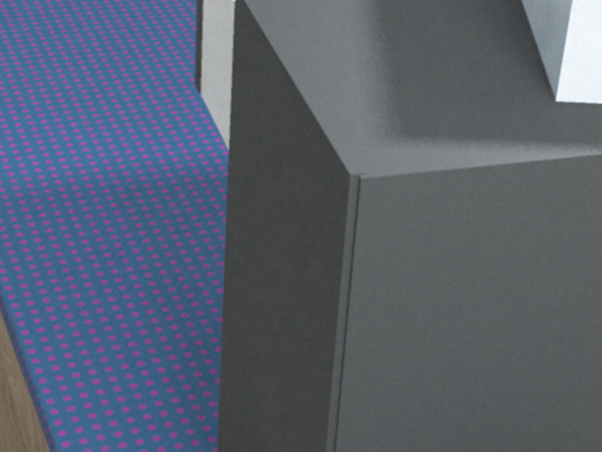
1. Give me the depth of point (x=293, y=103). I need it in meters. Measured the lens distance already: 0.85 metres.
0.85
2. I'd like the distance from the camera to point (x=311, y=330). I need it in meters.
0.87
